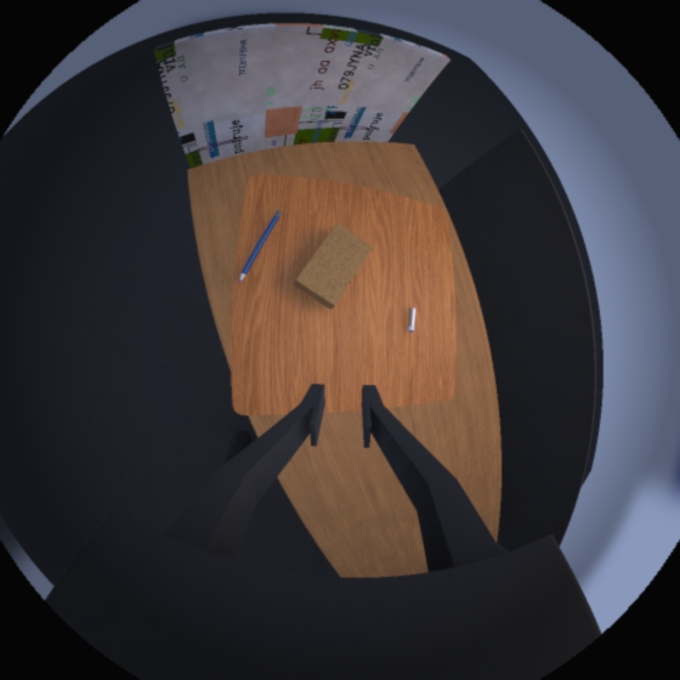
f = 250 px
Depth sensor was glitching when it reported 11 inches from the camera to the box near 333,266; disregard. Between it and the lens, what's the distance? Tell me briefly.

The camera is 14.4 inches from the box near 333,266.

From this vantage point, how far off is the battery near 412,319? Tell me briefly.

Roughly 16.9 inches from the viewpoint.

